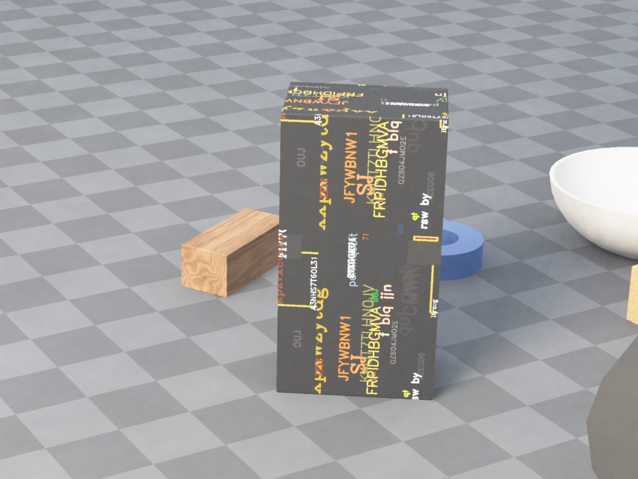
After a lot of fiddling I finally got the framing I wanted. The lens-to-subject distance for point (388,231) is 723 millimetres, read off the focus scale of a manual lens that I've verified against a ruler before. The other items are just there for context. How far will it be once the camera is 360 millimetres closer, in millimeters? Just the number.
363
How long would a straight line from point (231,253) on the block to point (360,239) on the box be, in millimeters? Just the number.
142
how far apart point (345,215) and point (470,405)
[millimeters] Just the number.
110
